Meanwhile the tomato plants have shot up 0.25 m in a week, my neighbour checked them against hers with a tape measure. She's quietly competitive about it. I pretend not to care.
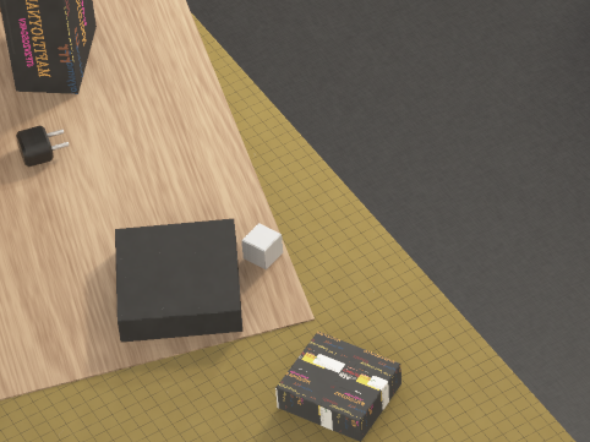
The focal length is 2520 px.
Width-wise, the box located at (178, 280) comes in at 0.11 m.
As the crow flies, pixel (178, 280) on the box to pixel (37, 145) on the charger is 0.24 m.
